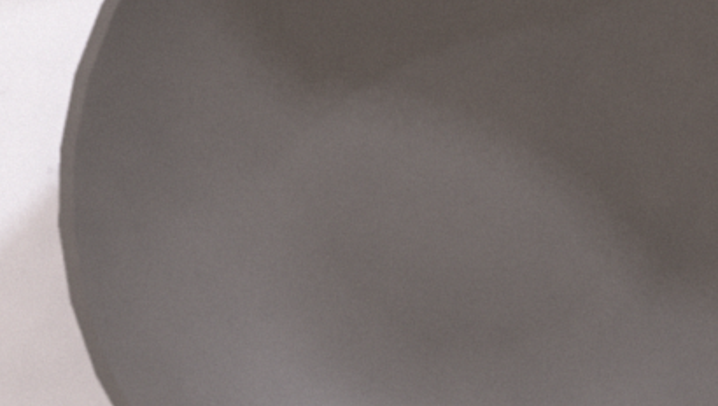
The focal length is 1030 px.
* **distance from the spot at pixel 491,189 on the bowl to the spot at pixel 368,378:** 5.3 cm
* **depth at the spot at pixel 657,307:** 24.2 cm
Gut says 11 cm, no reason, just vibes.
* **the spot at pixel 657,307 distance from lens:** 24.2 cm
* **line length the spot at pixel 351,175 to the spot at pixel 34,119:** 7.8 cm
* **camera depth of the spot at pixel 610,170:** 24.5 cm
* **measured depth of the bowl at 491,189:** 24.4 cm
